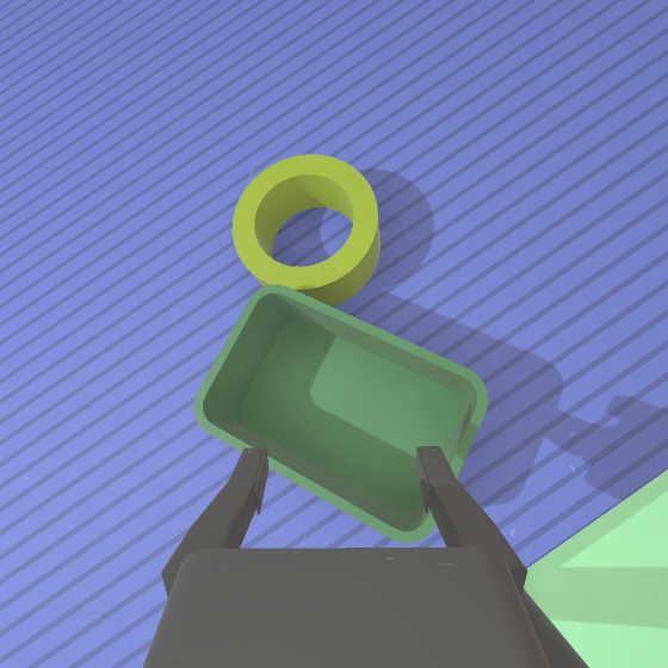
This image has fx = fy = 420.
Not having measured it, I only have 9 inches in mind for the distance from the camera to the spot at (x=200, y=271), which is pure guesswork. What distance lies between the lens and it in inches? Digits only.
14

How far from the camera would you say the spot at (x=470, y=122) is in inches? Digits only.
14

